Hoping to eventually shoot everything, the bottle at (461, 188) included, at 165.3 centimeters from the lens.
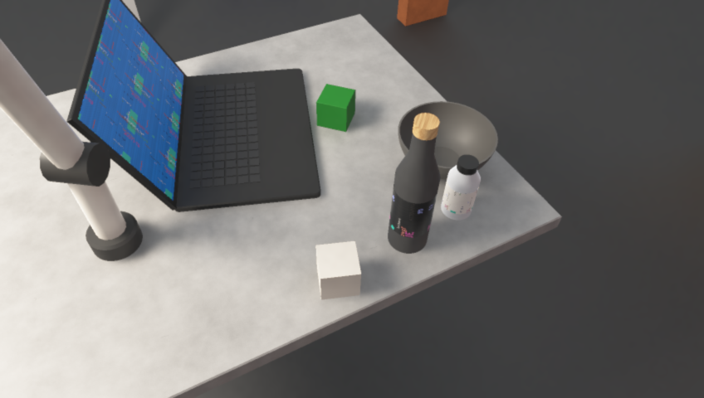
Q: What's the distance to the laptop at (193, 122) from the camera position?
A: 94.8 centimeters
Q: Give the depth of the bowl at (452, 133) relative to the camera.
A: 93.4 centimeters
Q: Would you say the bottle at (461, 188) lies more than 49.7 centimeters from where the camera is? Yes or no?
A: yes
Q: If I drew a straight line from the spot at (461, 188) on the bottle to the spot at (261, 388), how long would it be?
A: 79.2 centimeters
